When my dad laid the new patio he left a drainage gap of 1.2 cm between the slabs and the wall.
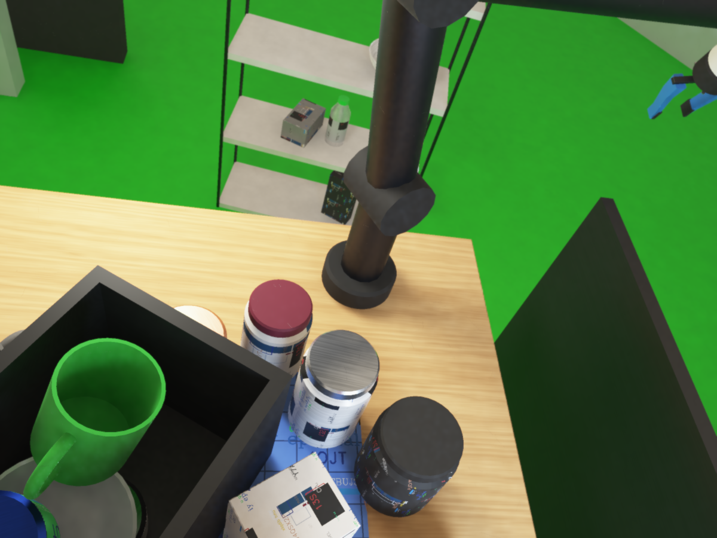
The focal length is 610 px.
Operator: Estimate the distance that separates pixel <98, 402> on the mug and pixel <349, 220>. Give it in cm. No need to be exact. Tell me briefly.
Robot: Roughly 147 cm.
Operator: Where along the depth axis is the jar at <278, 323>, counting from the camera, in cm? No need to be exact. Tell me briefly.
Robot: About 60 cm from the camera.
